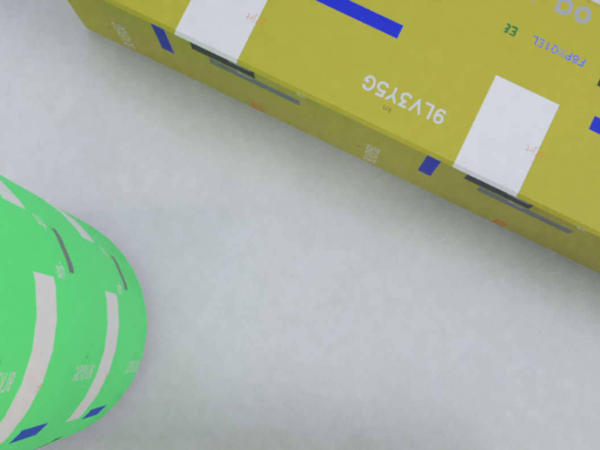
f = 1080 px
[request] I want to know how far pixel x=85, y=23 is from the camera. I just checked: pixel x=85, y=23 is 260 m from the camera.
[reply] It looks closer to 255 mm, so I'd double-check that 260 m.
